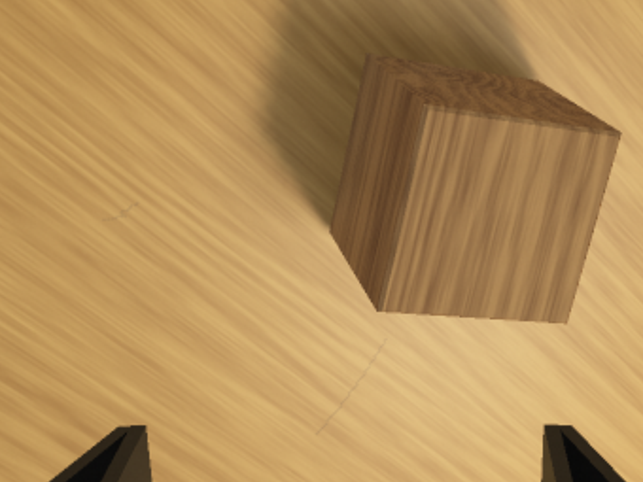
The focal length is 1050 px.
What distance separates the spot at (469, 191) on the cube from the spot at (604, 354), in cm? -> ~10.8 cm
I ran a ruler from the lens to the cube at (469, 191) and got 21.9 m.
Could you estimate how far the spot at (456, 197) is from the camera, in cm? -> Close to 21.9 cm.
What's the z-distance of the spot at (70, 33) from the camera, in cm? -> 23.5 cm from the camera.
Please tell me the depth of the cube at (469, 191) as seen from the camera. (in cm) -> Roughly 21.9 cm. The 21.9 m figure must have the wrong number or unit.
